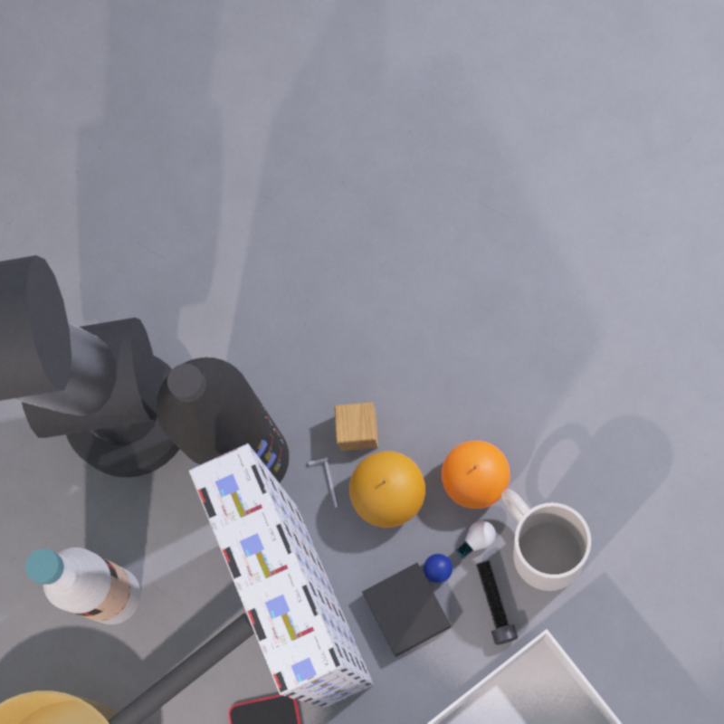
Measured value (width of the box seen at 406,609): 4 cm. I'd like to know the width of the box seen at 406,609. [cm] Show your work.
Real size = 4.0 cm (from the question)
So the width is 4.0 cm.
